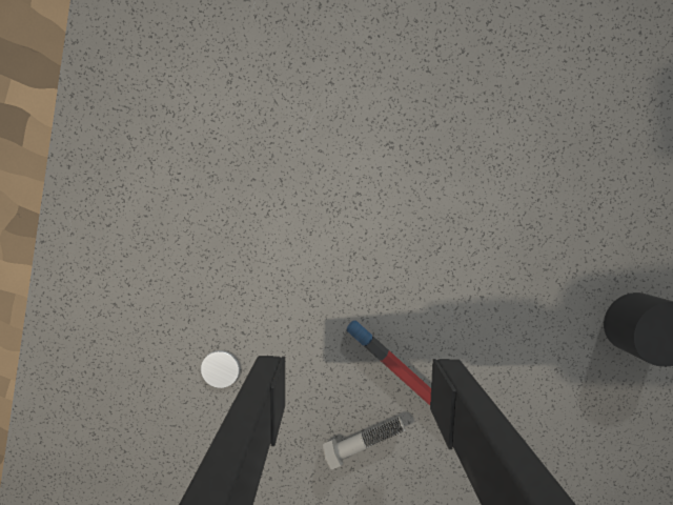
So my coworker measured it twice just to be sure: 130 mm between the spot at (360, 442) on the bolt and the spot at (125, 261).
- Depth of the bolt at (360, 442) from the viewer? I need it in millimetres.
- 157 mm
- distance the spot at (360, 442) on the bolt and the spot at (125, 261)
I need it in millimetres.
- 130 mm
